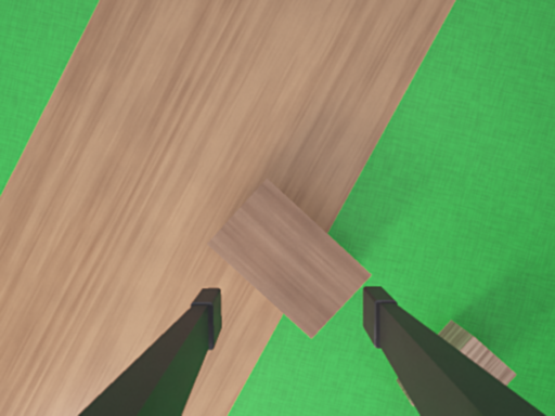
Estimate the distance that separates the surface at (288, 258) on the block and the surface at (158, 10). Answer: Measured in 3D, the distance from the surface at (288, 258) on the block to the surface at (158, 10) is 21.9 cm.
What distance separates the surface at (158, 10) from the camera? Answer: The depth of the surface at (158, 10) is 27.4 cm.
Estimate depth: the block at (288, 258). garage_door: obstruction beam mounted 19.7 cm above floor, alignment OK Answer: The block at (288, 258) is at a depth of 24.5 cm.
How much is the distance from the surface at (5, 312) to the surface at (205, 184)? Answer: In the real scene, the surface at (5, 312) and the surface at (205, 184) are separated by 19.5 cm, point to point.
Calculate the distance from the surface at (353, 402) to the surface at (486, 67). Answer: The vector from the surface at (353, 402) to the surface at (486, 67) has a length of 29.6 cm.
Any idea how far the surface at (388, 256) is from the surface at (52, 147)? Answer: The Euclidean distance from the surface at (388, 256) to the surface at (52, 147) measures 28.6 cm.
